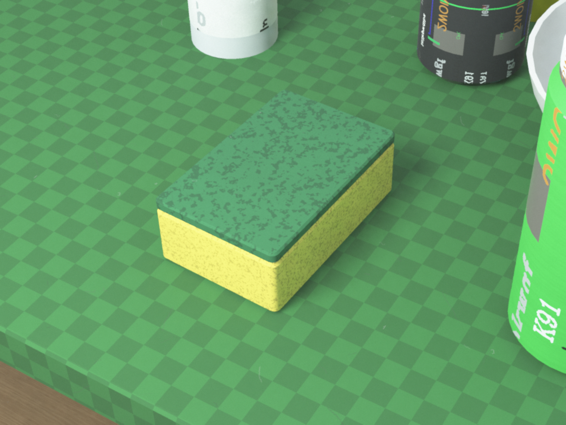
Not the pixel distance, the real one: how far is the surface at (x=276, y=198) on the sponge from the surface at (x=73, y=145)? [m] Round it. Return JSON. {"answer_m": 0.15}
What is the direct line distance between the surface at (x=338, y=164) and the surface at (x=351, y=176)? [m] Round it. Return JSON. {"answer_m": 0.01}
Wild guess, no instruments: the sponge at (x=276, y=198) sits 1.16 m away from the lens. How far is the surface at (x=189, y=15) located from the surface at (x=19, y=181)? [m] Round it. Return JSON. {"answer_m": 0.16}
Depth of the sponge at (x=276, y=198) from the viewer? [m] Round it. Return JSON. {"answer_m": 0.48}
